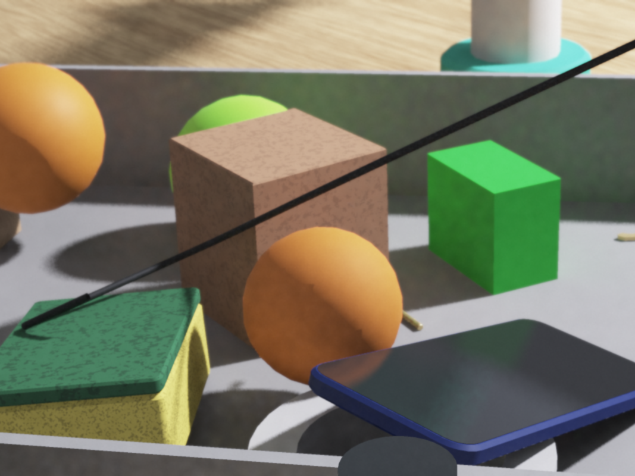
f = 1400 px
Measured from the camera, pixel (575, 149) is 77 centimetres away.
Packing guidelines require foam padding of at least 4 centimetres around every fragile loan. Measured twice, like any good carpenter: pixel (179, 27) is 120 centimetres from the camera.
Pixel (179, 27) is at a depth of 120 centimetres.
